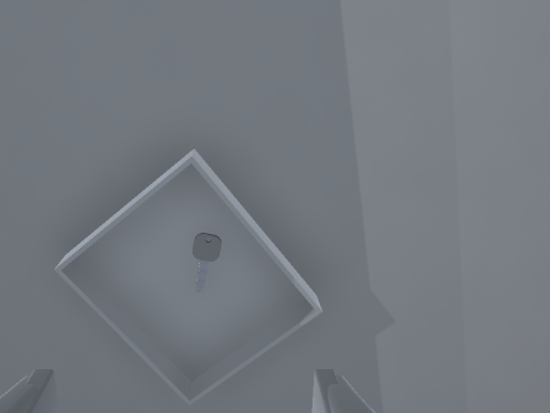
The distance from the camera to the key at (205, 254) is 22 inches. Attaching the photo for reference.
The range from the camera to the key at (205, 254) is 22 inches.
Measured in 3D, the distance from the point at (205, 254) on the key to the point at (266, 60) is 8 inches.
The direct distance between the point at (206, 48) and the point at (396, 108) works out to 7 inches.
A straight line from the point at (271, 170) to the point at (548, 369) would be 15 inches long.
